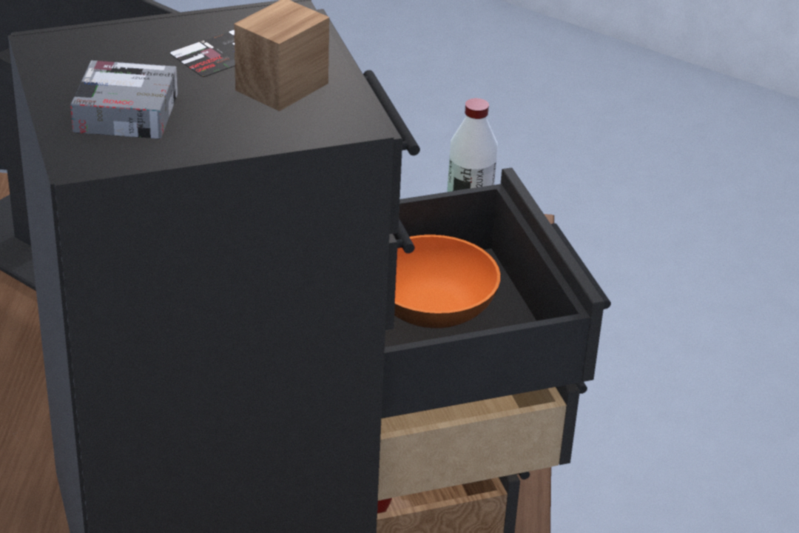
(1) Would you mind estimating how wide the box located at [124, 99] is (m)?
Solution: 0.08
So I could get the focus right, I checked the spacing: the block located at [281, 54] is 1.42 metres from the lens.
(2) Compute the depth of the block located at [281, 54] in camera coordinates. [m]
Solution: 1.42
